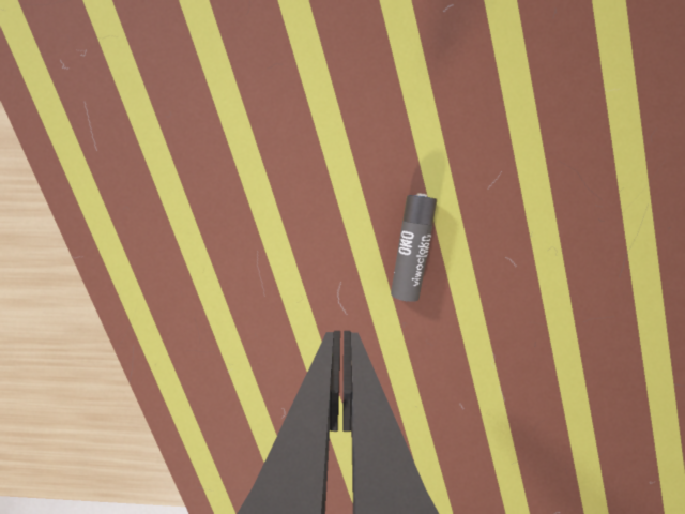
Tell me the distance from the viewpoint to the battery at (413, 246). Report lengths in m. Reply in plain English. The battery at (413, 246) has a depth from the camera of 0.143m.
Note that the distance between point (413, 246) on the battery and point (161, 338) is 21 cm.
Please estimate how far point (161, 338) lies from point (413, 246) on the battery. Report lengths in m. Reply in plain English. In the real scene, point (413, 246) on the battery and point (161, 338) are separated by 0.21m, point to point.
